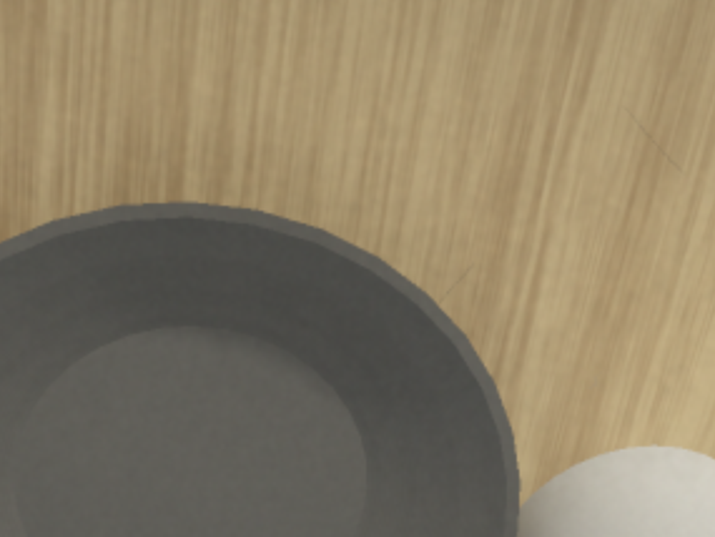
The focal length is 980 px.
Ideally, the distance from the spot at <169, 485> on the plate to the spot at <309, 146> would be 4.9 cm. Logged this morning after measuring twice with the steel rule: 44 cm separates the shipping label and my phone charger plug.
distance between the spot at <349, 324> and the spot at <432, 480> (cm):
4.4
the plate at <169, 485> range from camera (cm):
22.5
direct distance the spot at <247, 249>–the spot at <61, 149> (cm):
4.4
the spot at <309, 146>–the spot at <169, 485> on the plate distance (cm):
8.5
